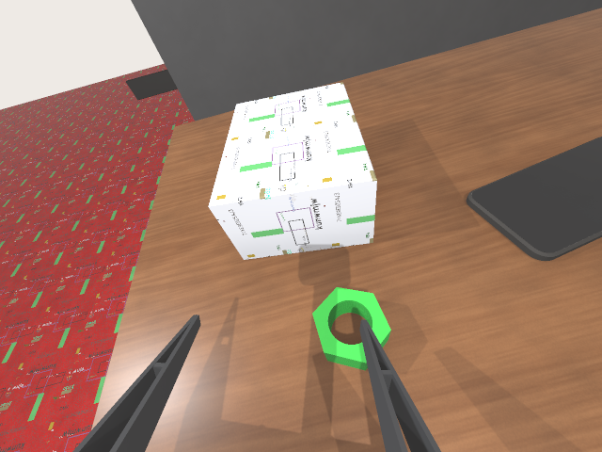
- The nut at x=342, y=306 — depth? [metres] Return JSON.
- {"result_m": 0.159}
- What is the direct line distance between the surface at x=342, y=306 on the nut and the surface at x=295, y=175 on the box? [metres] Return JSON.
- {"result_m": 0.088}
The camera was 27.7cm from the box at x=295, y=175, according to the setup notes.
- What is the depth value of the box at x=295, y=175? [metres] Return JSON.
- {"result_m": 0.277}
